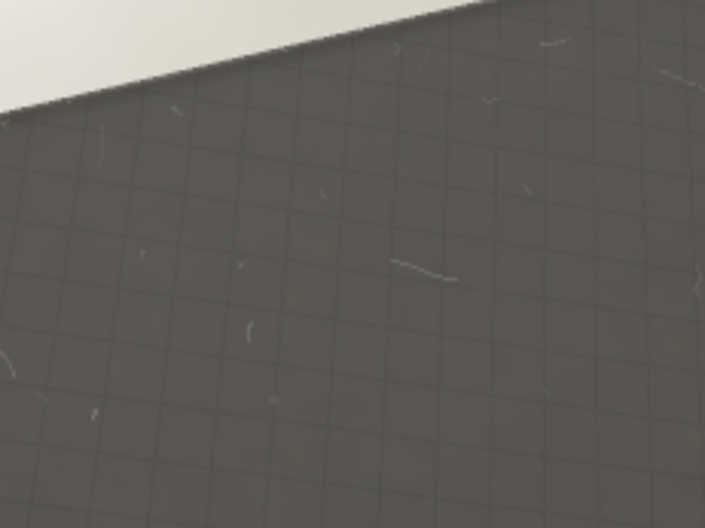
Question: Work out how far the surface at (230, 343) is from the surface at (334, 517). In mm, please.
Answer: Approximately 39 mm.

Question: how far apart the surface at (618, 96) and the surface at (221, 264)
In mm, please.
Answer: Approximately 102 mm.

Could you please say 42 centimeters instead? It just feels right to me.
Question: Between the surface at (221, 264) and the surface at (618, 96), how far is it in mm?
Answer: Approximately 102 mm.

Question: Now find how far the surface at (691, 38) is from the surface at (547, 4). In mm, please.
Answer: Approximately 35 mm.

